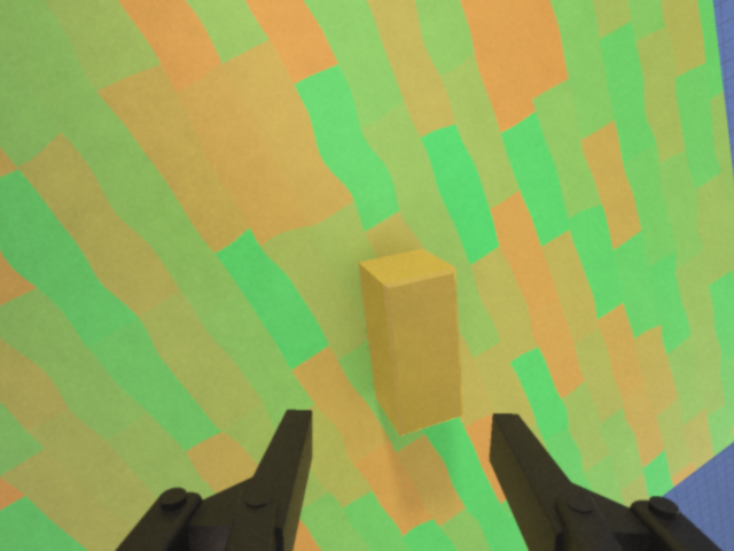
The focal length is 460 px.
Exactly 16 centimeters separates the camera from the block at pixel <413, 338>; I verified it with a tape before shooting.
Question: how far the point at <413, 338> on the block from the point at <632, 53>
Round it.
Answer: about 15 centimeters

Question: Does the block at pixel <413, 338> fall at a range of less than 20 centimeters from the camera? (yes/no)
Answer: yes

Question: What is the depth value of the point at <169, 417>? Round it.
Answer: about 17 centimeters

